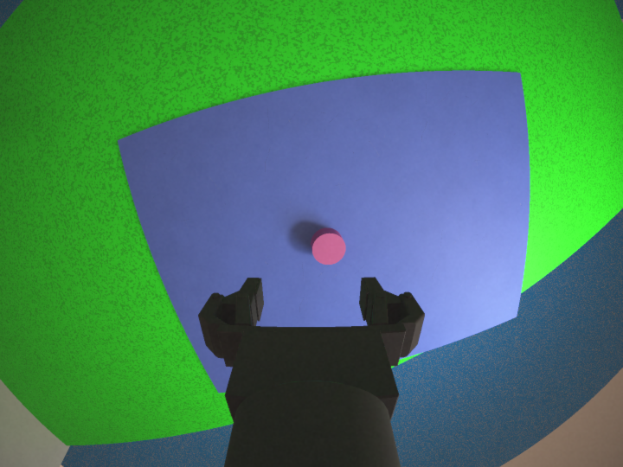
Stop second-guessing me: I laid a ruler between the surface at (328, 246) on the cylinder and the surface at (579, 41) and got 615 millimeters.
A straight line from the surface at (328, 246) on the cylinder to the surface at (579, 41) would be 615 millimeters long.
